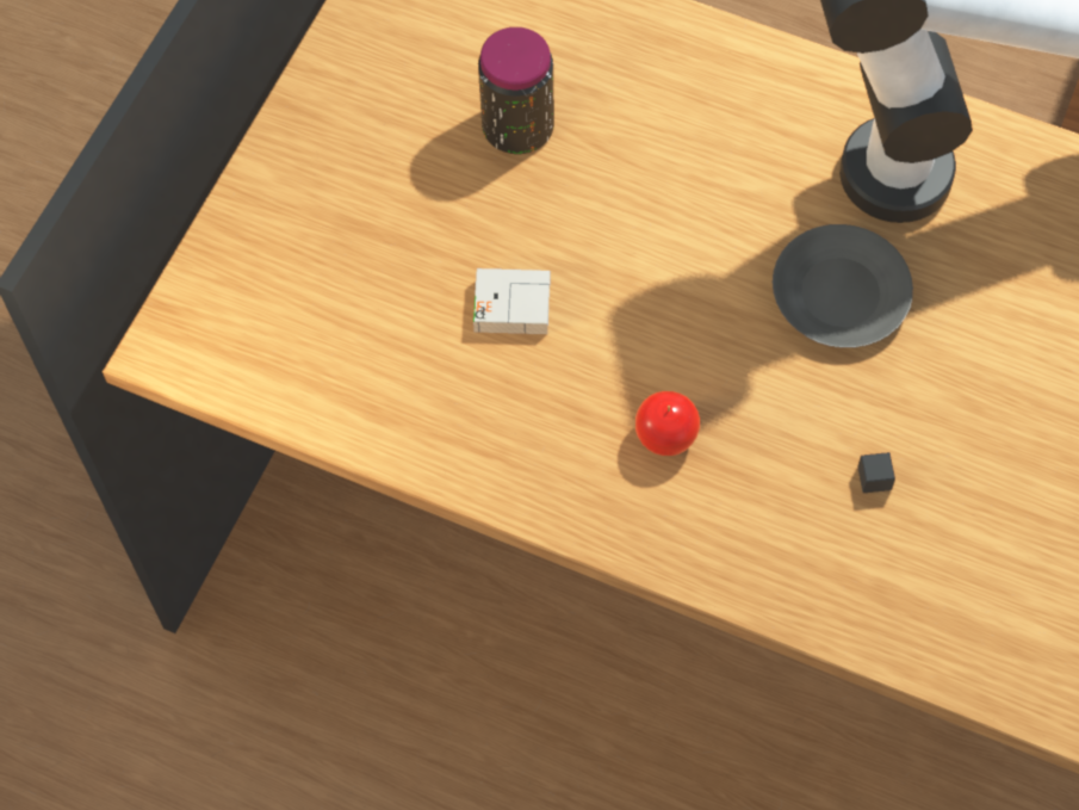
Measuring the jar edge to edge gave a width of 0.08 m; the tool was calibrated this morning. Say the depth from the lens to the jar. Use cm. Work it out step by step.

Real size = 8.0 cm (as stated)
Opposite edges: (479, 90), (553, 90)
Apparent size = 553 - 479 = 74 px
Focal length ≈ 2130 px
Distance from the camera = focal length * real size / apparent size = 2130 * 8.0 / 74 = 230.3 cm
